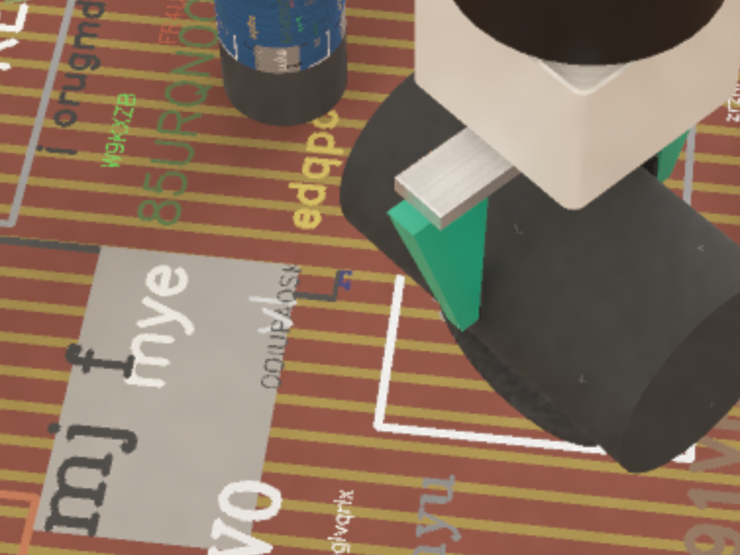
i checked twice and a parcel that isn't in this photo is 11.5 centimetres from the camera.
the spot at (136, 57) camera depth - 114.6 centimetres
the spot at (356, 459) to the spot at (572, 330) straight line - 41.8 centimetres
